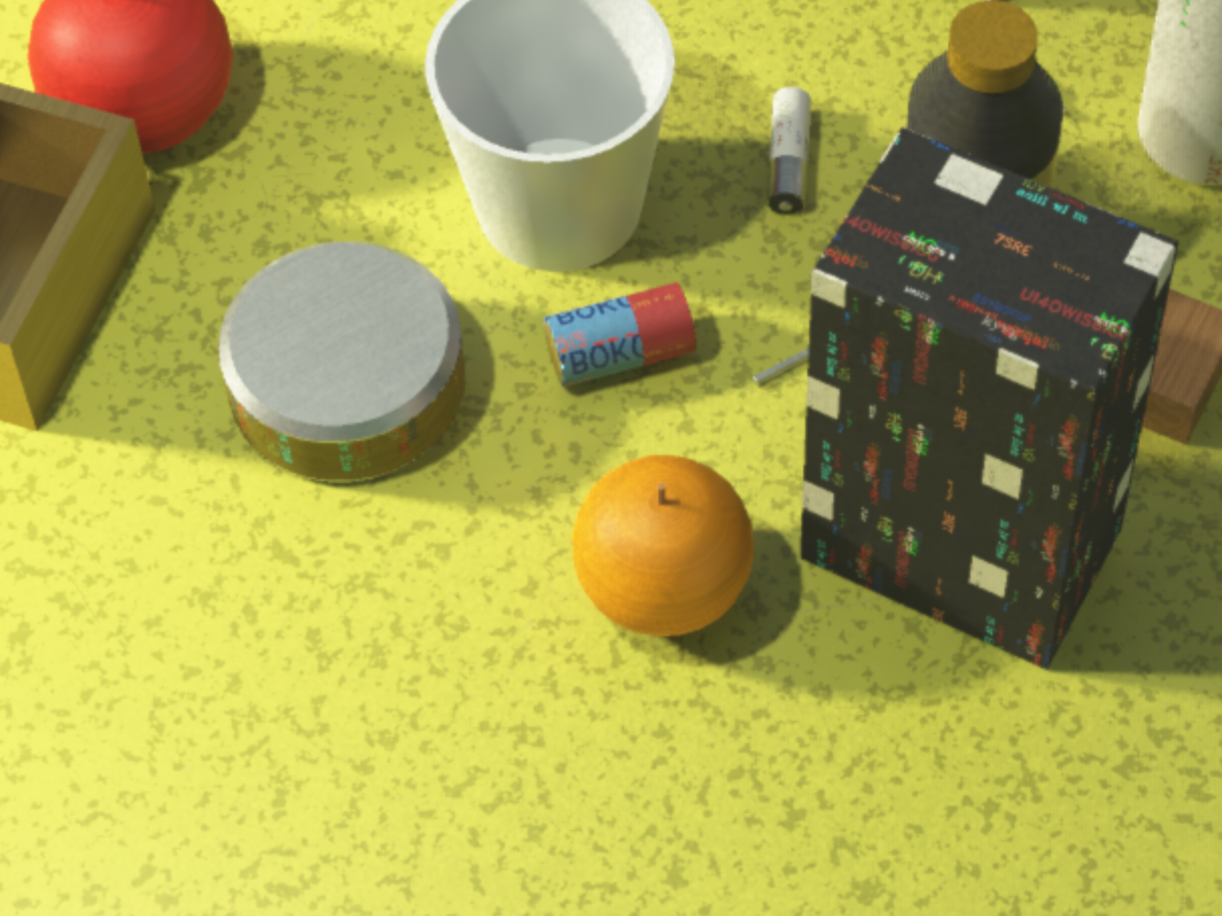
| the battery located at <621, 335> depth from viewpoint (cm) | 118.7 |
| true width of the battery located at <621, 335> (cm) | 2.4 |
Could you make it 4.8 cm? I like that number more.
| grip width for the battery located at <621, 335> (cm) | 2.4 |
